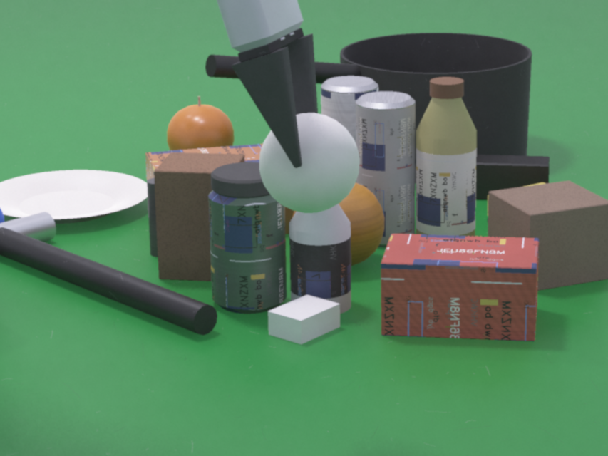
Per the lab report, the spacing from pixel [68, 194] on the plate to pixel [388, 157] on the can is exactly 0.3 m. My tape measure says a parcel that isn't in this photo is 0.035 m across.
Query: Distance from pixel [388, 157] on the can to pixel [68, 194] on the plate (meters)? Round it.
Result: From what you told me, 0.3 m.
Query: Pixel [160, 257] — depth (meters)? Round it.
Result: Depth: 1.2 m.
